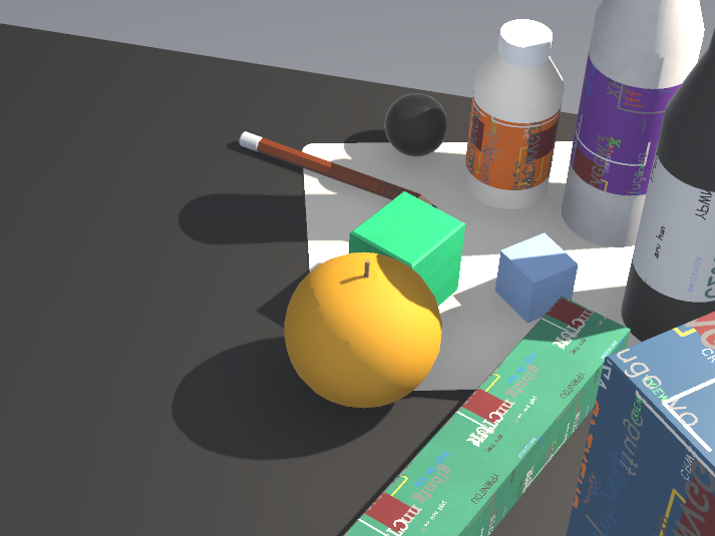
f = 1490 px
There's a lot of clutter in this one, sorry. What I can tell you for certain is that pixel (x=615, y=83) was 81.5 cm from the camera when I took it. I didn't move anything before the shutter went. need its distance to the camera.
It's 81.5 cm.
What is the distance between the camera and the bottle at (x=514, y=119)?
That's 86.4 cm.
